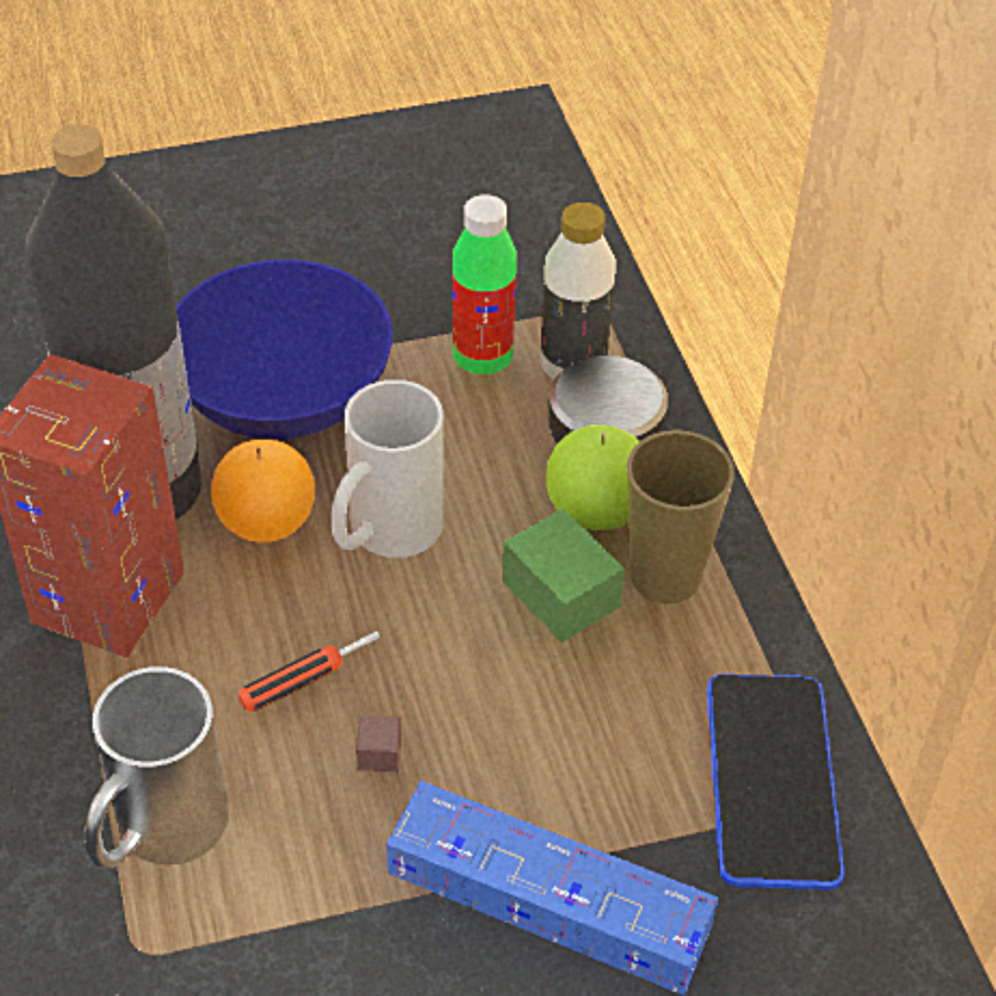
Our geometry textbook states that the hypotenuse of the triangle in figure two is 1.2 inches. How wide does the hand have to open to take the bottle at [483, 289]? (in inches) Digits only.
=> 1.7
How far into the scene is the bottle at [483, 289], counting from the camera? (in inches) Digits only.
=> 53.1
